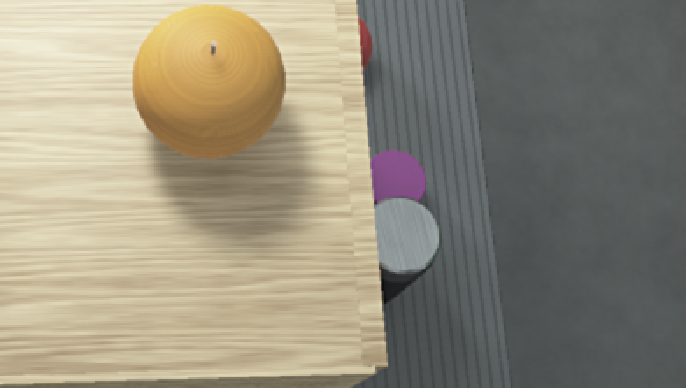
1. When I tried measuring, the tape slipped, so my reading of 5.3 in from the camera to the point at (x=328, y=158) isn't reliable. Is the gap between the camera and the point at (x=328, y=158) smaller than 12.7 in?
no
